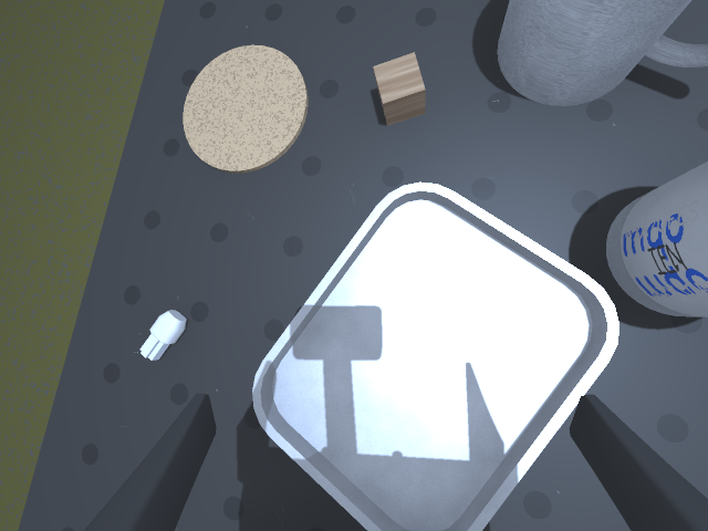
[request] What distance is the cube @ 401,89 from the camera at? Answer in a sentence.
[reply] The z-distance from the camera to the cube @ 401,89 is 0.201 m.
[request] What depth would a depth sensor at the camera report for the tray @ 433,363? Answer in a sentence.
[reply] Relative to the camera, the tray @ 433,363 sits at a depth of 0.199 m.
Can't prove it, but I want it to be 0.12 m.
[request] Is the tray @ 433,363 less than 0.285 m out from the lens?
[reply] yes
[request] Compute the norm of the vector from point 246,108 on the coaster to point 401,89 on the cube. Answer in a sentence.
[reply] A straight line from point 246,108 on the coaster to point 401,89 on the cube would be 0.111 m long.
